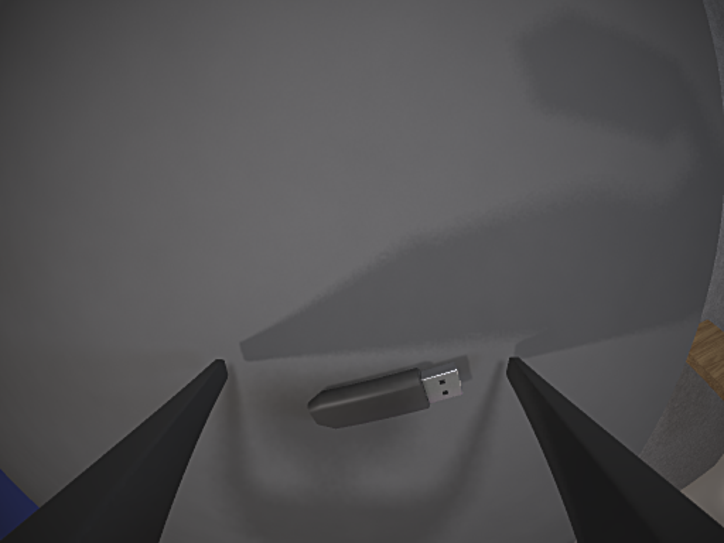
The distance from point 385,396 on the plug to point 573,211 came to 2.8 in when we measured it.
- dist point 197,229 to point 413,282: 2.2 in
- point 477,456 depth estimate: 4.3 in
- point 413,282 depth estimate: 3.1 in
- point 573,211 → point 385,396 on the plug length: 2.8 in
